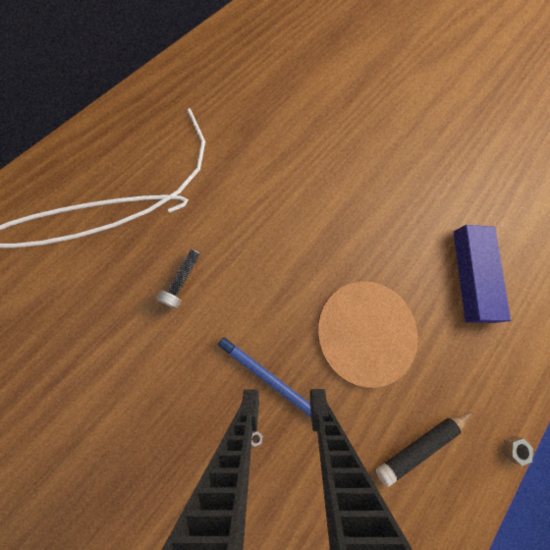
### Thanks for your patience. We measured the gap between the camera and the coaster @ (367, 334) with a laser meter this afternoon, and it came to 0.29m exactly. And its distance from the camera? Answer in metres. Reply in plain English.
The range from the camera to the coaster @ (367, 334) is 0.29m.

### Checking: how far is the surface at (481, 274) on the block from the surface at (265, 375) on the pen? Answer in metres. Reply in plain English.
The straight-line distance between the surface at (481, 274) on the block and the surface at (265, 375) on the pen is 0.219m.

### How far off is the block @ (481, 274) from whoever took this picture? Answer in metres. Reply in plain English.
The depth of the block @ (481, 274) is 0.305m.

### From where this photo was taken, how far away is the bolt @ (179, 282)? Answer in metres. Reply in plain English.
The bolt @ (179, 282) is at a depth of 0.266m.

